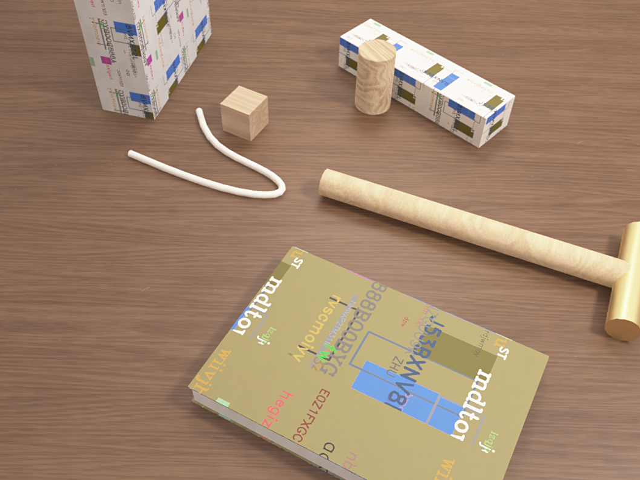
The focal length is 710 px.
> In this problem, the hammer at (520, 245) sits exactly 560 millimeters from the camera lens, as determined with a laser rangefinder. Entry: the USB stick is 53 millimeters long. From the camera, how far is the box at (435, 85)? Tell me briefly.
Seen from the camera, the box at (435, 85) lies at a depth of 665 millimeters.
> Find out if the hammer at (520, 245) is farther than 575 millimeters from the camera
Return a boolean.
false
